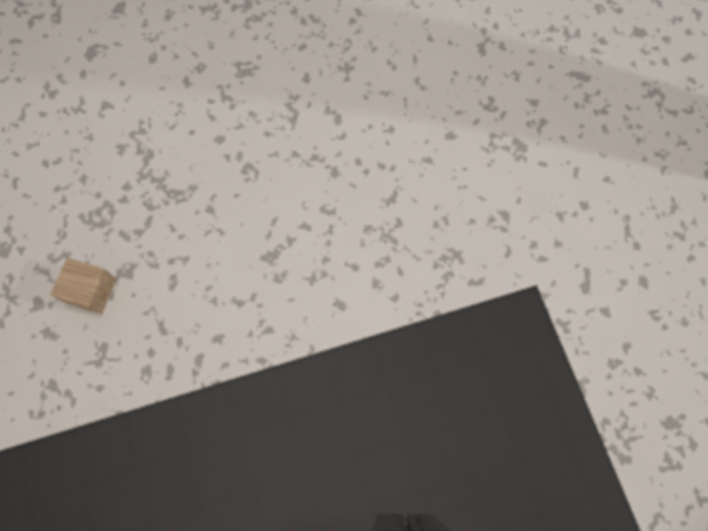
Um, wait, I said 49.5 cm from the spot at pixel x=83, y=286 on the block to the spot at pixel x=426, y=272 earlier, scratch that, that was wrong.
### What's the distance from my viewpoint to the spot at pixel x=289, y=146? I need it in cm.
42.9

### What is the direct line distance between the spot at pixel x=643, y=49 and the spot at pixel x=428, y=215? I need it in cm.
22

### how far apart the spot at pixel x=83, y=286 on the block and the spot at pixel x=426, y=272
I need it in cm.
22.2

